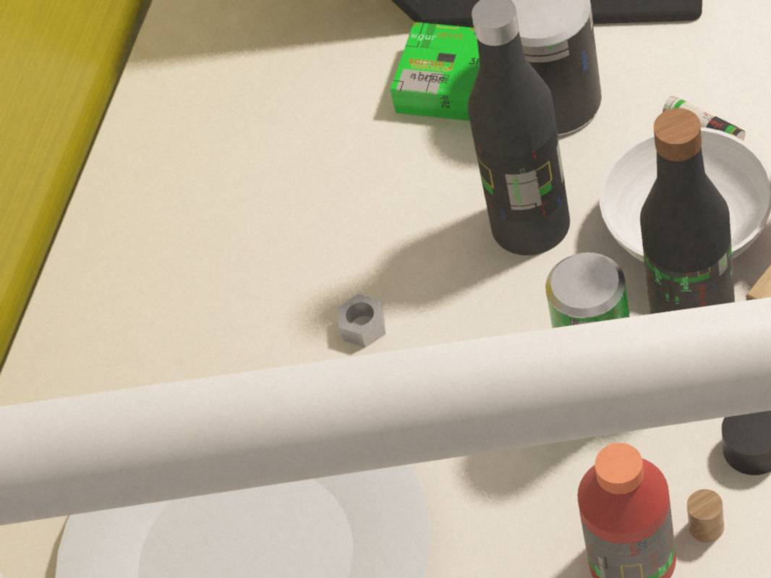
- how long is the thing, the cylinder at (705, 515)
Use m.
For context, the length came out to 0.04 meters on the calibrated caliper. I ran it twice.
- 0.04 meters
